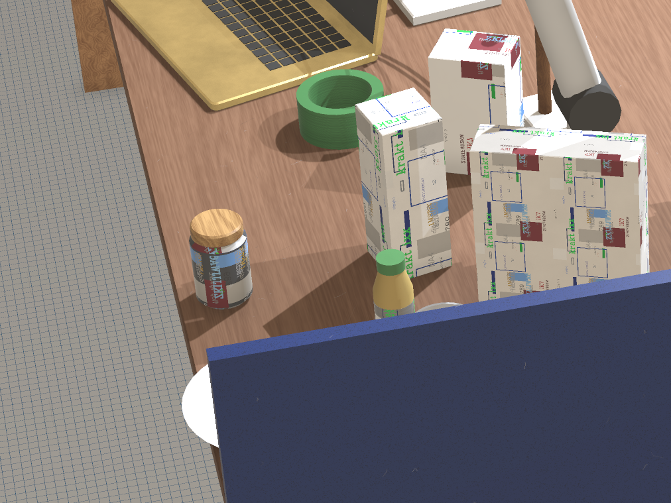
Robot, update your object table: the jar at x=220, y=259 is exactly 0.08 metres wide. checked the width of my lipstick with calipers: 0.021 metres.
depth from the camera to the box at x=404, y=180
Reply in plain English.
The box at x=404, y=180 sits 4.1 metres from the camera.

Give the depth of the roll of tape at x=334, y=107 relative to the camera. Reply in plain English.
The distance from the camera to the roll of tape at x=334, y=107 is 4.58 metres.

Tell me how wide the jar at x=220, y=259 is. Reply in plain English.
For the jar at x=220, y=259, the width is 0.08 metres.

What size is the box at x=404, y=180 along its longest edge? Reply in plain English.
Along its longest axis, the box at x=404, y=180 measures 0.27 metres.

